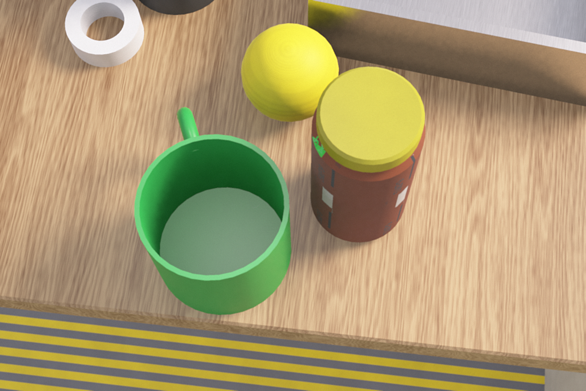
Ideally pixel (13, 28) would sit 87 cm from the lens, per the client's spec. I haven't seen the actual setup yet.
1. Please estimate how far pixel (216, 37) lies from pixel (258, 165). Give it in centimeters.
14.9 cm
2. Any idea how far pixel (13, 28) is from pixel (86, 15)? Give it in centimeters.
5.8 cm
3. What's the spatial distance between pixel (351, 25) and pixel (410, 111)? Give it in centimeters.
14.5 cm
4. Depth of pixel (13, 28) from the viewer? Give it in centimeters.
68.4 cm
